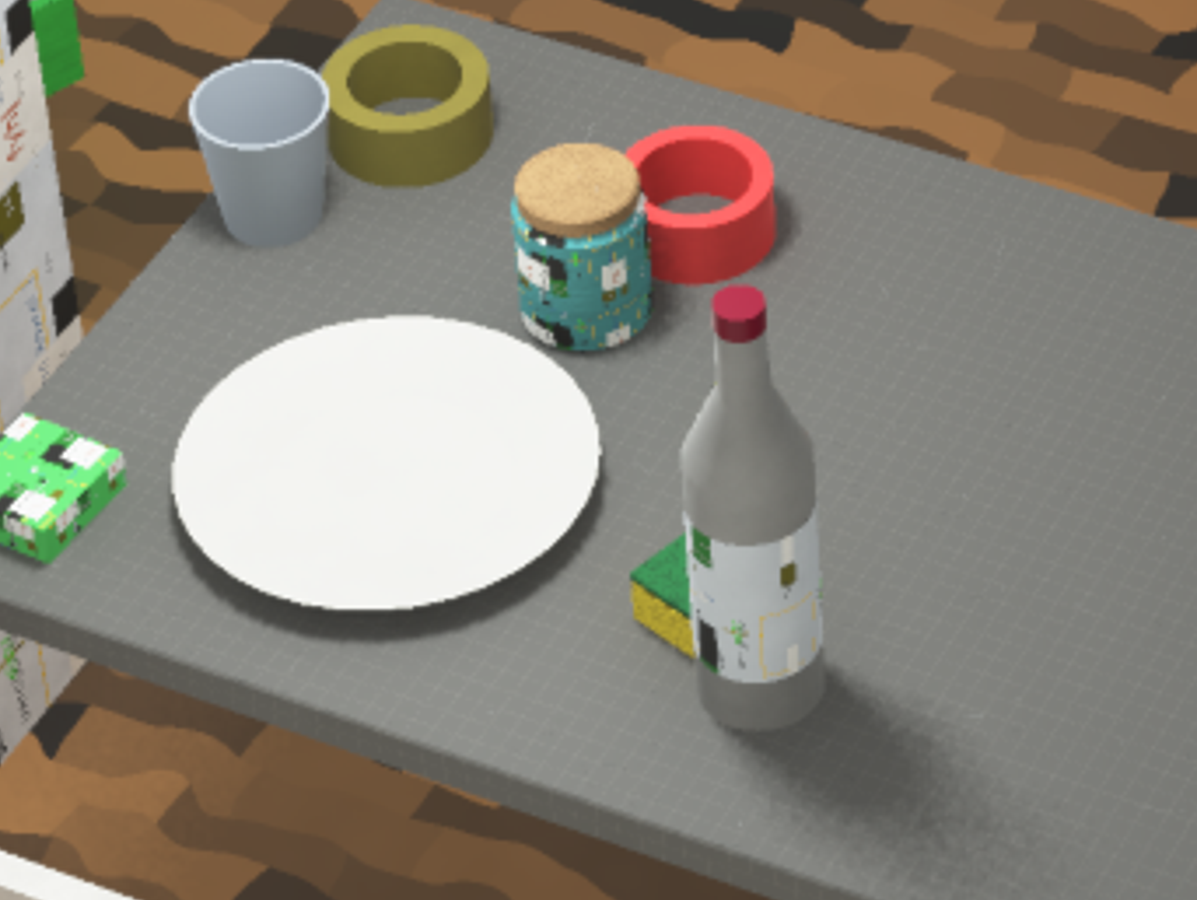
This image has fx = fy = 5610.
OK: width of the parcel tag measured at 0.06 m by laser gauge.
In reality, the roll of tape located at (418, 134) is 0.11 m wide.
